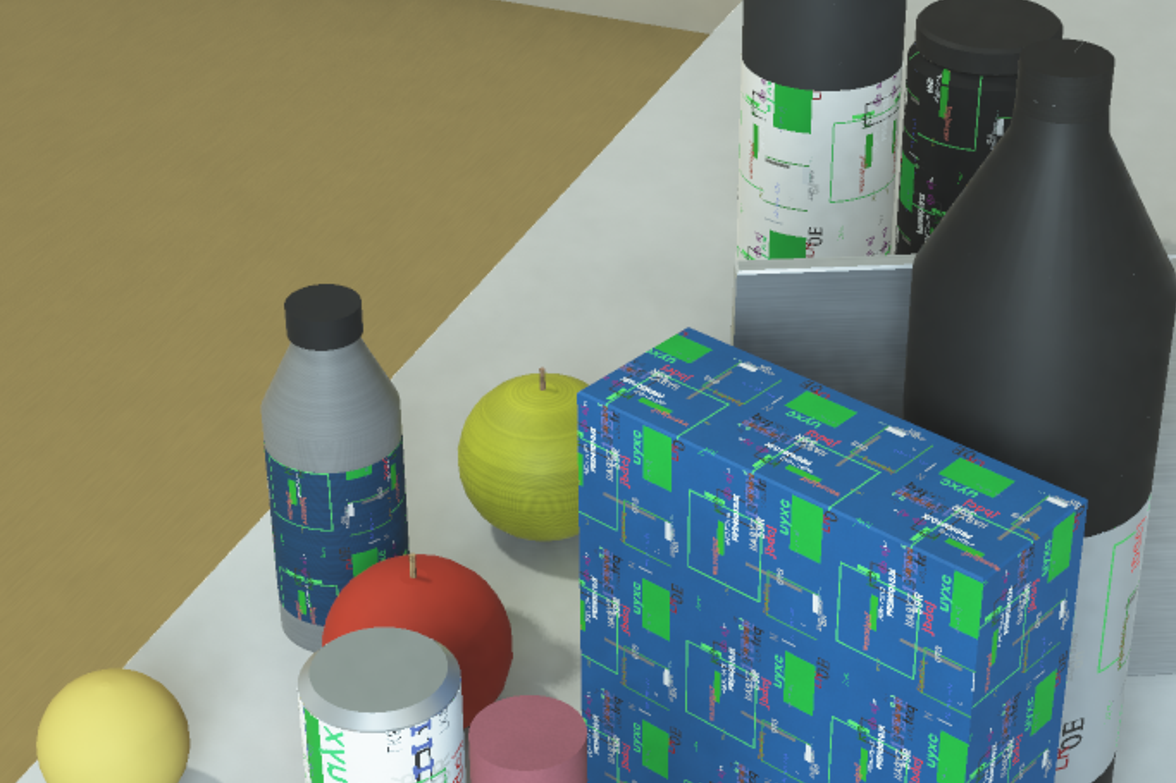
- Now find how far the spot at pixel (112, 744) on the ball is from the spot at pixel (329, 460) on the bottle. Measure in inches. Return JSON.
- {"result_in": 5.6}
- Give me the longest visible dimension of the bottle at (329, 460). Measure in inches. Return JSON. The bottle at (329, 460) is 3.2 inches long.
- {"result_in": 3.2}
